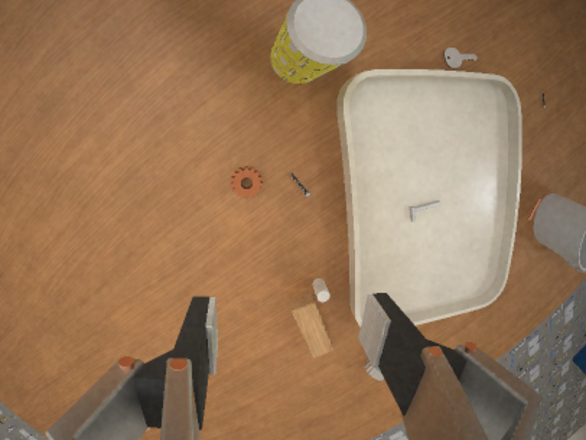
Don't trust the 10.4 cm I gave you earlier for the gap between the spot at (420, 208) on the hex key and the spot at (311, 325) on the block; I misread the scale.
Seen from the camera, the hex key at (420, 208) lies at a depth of 36.9 cm.
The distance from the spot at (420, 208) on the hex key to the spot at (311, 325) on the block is 19.1 cm.
